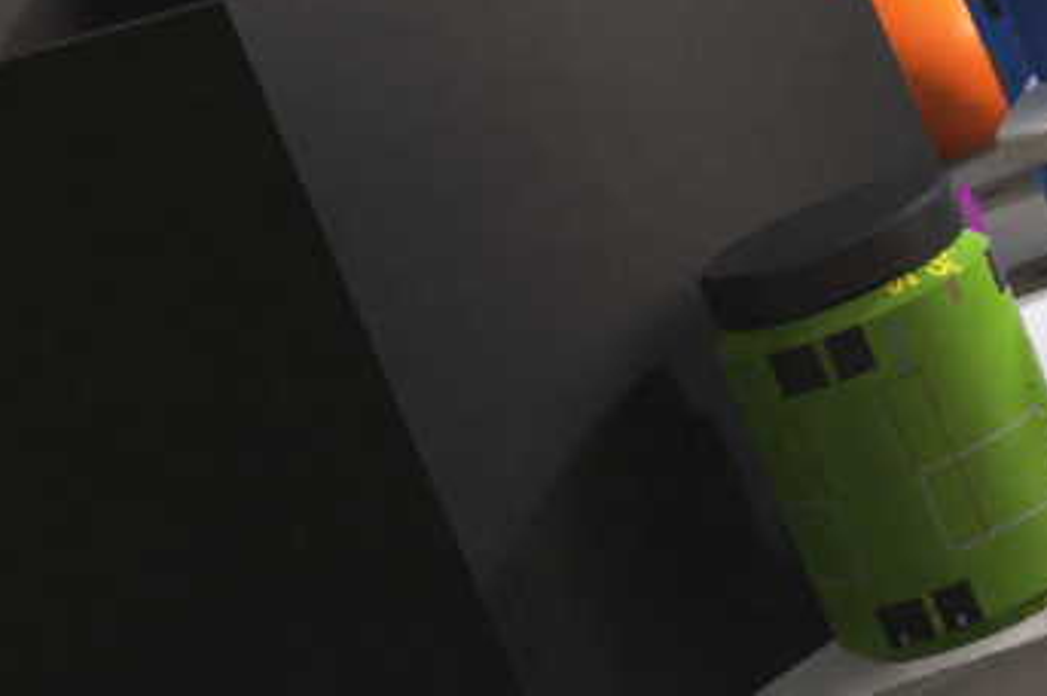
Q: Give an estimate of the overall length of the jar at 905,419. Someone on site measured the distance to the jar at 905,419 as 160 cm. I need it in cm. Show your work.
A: Distance = 160.0 cm (your figure)
Edge pixels: (814, 206), (992, 634)
Size in the image = sqrt((992 - 814)^2 + (634 - 206)^2) = 464 px
Focal length ≈ 6800 px
Real size = distance * size in the image / focal length = 160.0 * 464 / 6800 = 10.9 cm
